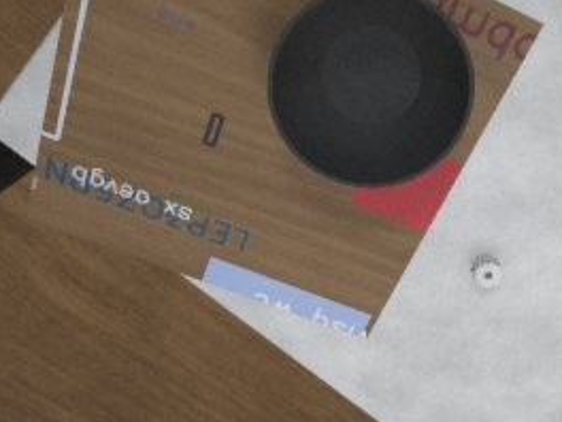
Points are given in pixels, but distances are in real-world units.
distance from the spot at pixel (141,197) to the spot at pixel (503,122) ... 26.2 cm.
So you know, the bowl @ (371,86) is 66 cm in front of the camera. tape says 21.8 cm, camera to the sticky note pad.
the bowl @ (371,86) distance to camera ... 66 cm.
